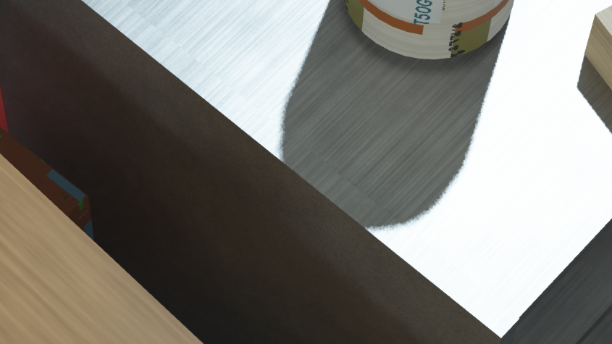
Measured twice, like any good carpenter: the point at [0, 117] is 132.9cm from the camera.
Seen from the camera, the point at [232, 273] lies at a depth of 116.3cm.
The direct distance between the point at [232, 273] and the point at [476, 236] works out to 20.5cm.
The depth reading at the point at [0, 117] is 132.9cm.
